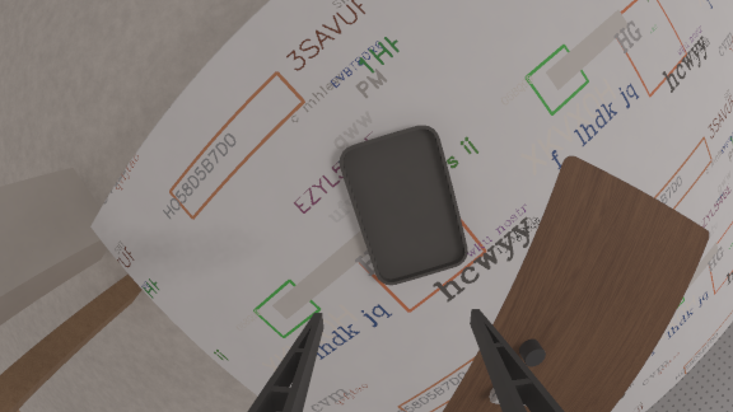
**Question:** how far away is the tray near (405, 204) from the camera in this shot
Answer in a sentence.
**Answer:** I'd say 32.5 centimeters.

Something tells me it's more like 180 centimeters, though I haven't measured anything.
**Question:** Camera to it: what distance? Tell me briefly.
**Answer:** Somewhere near 32.5 centimeters.

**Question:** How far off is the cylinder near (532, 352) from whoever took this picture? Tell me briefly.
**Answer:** Estimated at 34.3 centimeters.

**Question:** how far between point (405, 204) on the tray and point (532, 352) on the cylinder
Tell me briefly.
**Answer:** Somewhere around 23 centimeters.

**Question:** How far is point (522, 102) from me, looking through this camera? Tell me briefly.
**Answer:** About 30.1 centimeters.

